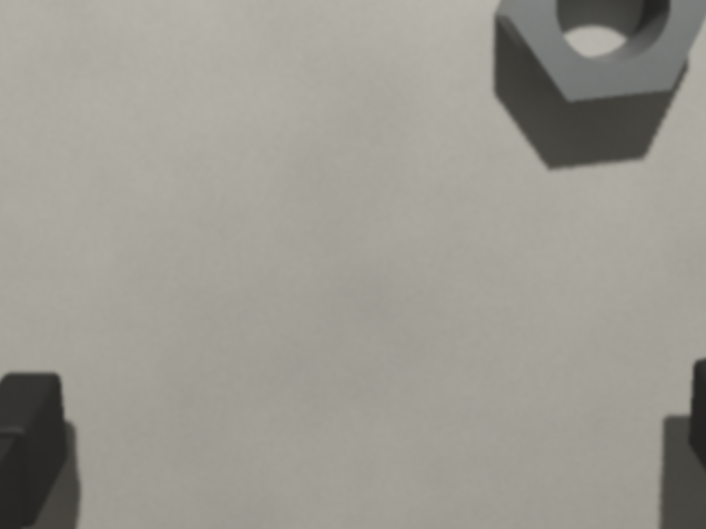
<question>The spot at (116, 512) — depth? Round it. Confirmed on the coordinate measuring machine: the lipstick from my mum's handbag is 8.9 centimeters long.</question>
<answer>Estimated at 18 centimeters.</answer>
